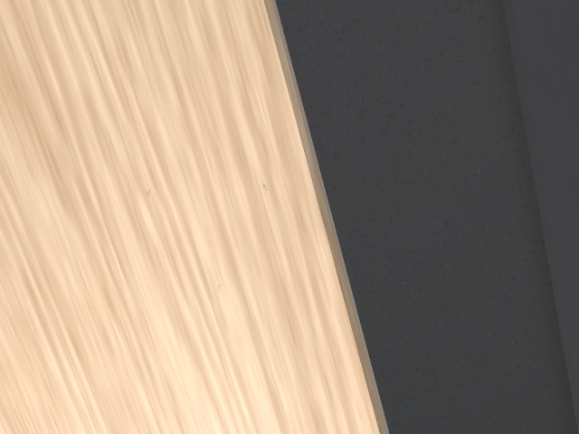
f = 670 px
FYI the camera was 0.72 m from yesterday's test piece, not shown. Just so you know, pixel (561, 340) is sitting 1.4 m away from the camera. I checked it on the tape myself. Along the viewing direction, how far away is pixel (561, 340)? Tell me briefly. Pixel (561, 340) has a depth from the camera of 1.4 m.
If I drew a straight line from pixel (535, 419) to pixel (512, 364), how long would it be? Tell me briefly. The distance from pixel (535, 419) to pixel (512, 364) is 0.147 m.
